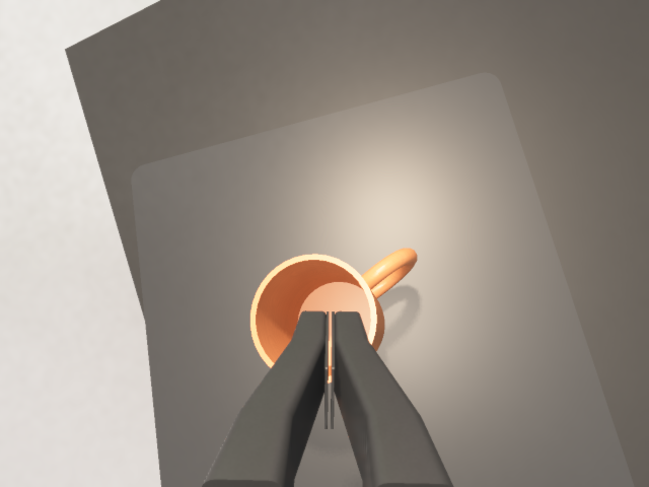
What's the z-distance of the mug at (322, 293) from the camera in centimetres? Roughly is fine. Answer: Approximately 34 centimetres.
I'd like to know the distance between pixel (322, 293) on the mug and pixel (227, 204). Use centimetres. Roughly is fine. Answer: Approximately 11 centimetres.
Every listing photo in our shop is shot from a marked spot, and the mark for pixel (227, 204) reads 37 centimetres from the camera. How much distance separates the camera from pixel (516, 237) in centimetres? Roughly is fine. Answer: Approximately 32 centimetres.
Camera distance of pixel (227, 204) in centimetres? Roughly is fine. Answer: 37 centimetres.
